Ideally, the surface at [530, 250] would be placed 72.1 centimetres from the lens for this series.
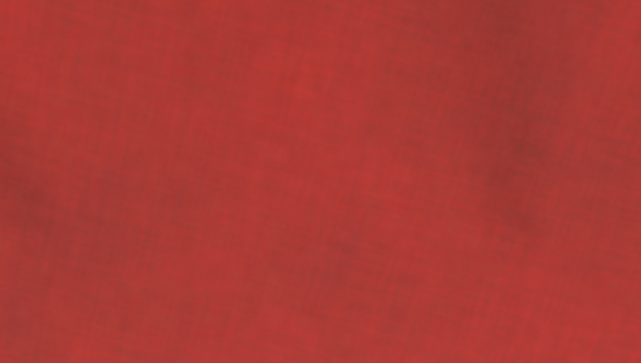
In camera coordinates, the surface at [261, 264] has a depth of 18.5 centimetres.
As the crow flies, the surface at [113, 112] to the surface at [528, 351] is 11.2 centimetres.
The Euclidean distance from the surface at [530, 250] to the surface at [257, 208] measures 6.3 centimetres.
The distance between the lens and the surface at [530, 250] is 18.2 centimetres.
